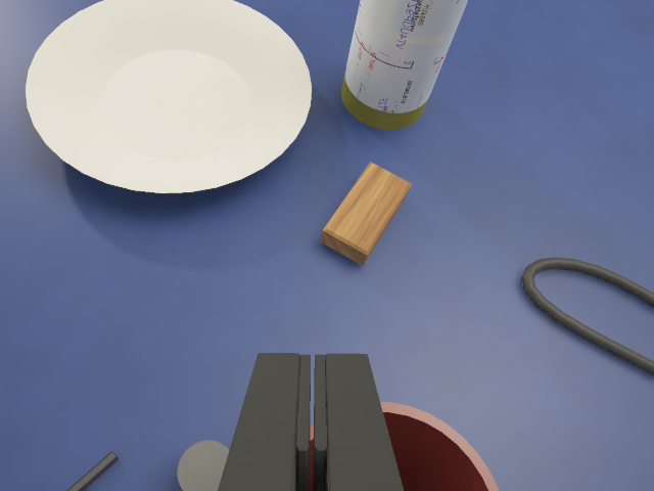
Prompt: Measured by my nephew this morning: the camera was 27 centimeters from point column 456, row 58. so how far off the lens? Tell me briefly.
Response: 27 centimeters.

